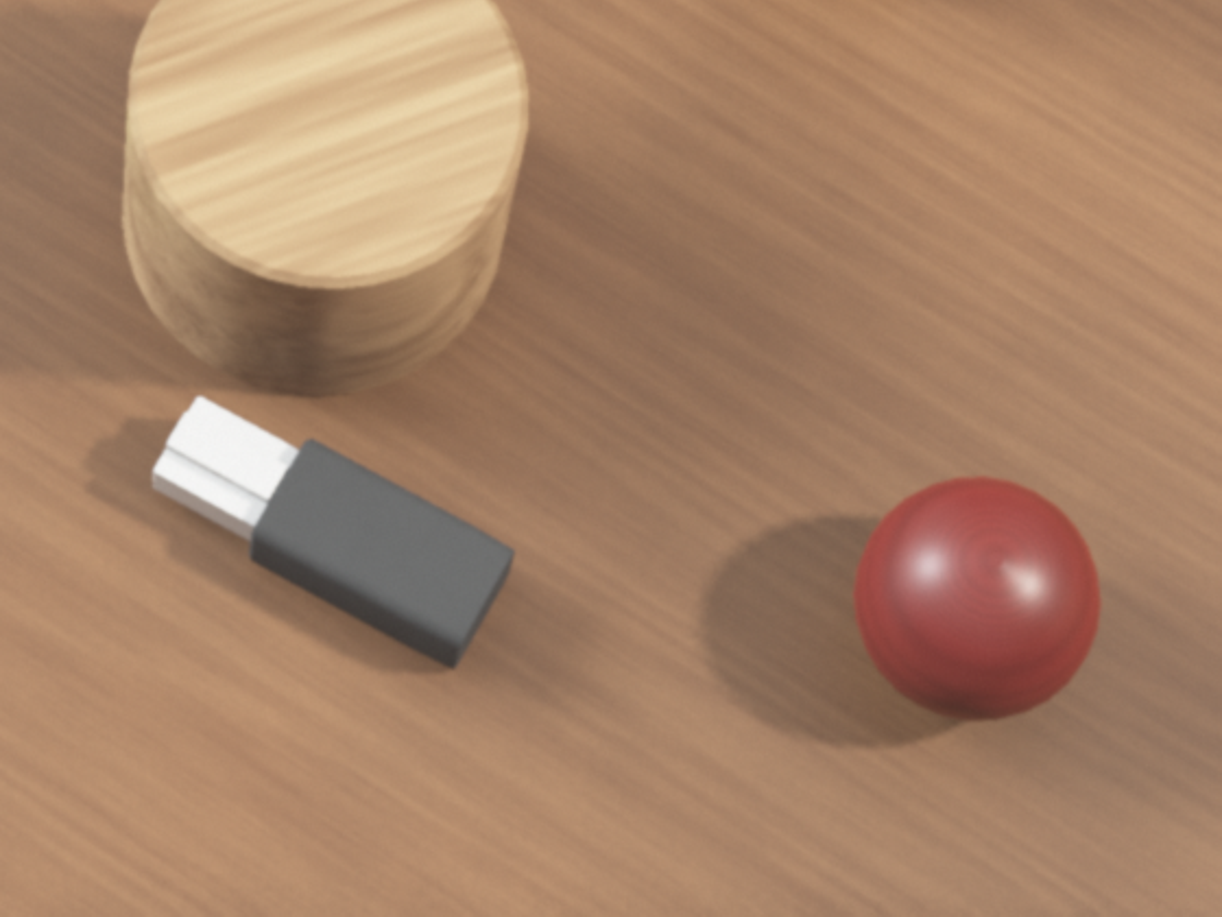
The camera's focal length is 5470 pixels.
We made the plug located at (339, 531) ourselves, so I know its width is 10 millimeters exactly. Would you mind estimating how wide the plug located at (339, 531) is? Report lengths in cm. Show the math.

True size ≈ 1.0 cm, as given
So the width is 1.0 cm.
